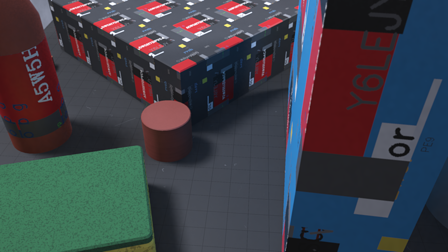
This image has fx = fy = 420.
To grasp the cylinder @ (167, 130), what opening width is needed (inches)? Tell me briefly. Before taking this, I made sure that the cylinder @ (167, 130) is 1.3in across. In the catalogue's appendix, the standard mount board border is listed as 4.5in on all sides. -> 1.3in wide.
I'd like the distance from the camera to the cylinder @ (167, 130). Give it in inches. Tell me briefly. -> That's 10.9in.
